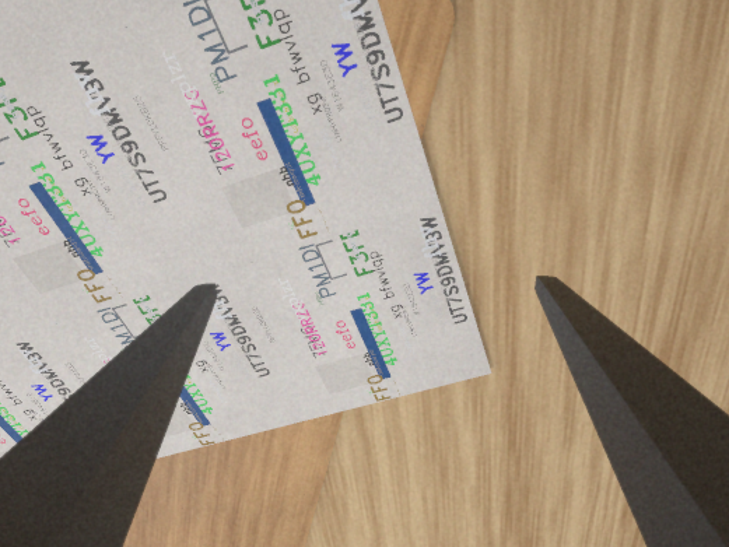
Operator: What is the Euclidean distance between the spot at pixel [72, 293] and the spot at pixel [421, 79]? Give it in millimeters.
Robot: around 153 millimeters
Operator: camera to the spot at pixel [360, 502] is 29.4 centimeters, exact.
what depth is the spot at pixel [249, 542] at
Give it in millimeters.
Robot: around 311 millimeters
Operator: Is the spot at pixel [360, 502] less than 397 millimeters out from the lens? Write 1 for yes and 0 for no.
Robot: 1
